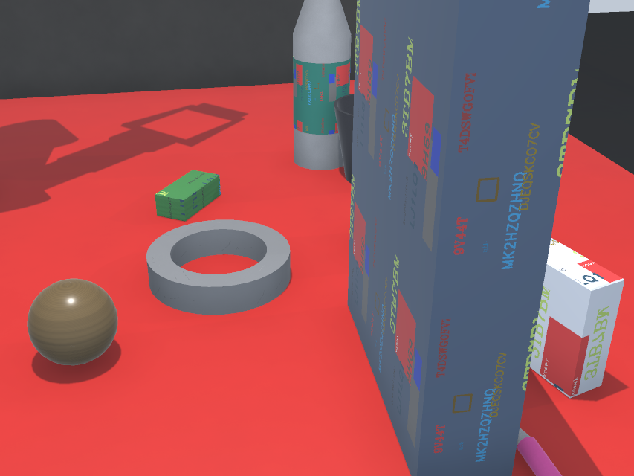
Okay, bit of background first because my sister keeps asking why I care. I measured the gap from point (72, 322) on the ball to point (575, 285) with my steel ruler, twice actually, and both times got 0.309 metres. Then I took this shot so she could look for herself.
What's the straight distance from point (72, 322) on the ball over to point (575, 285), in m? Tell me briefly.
No need to estimate: it's 0.309 metres.
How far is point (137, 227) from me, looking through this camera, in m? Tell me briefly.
0.693 metres from the camera.
